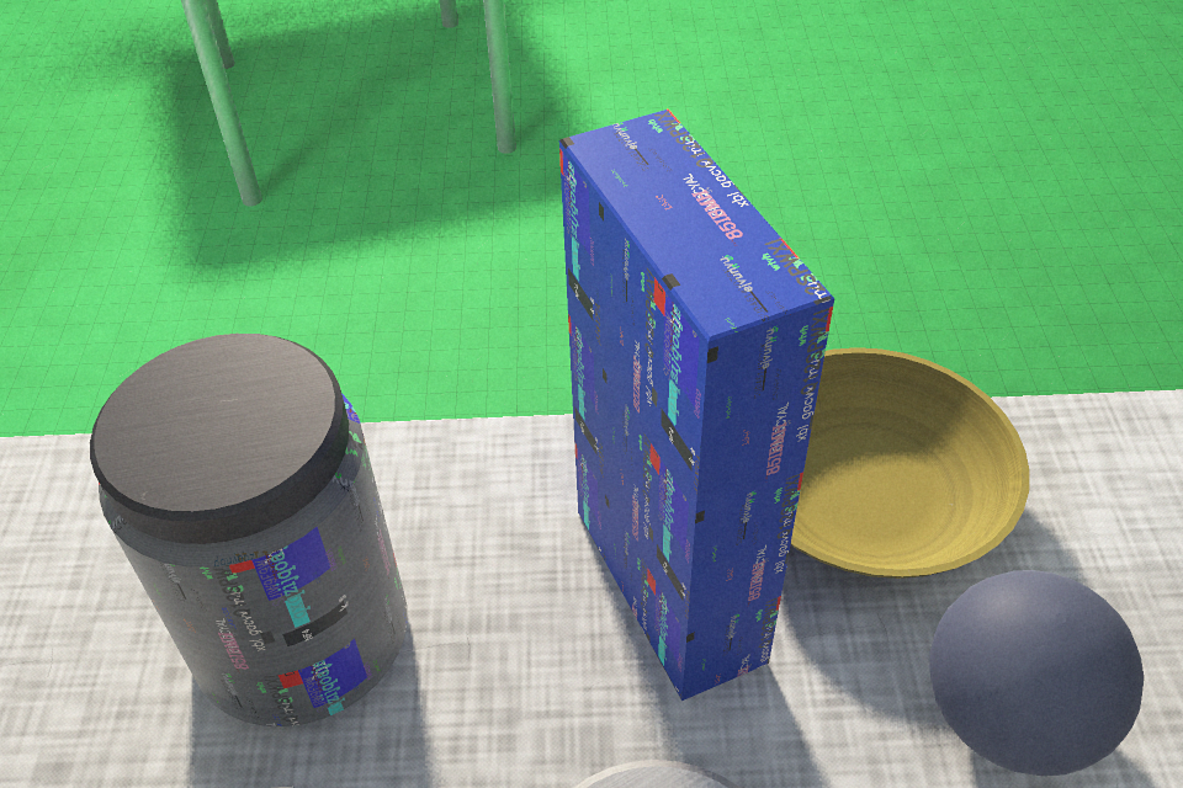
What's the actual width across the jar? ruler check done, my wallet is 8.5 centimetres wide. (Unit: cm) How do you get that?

Depth ≈ 36.2 cm
Edges: (145, 591), (371, 465)
Span in pixels = √((371 - 145)² + (591 - 465)²) = 259 px
Focal length ≈ 1160 px
Physical span = depth · span in pixels / focal length = 36.2 · 259 / 1160 = 8.1 cm
